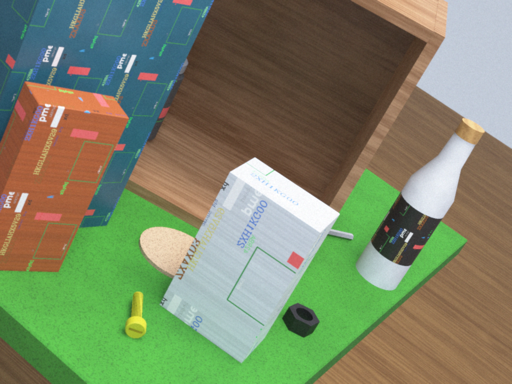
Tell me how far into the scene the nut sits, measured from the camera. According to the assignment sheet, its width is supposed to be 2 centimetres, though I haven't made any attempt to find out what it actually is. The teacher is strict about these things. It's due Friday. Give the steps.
True size ≈ 3.5 cm
Edges: (286, 311), (314, 328)
Apparent size = sqrt((314 - 286)^2 + (328 - 311)^2) = 33 px
Focal length ≈ 910 px
Depth = focal length * true size / apparent size = 910 * 3.5 / 33 = 96.5 cm
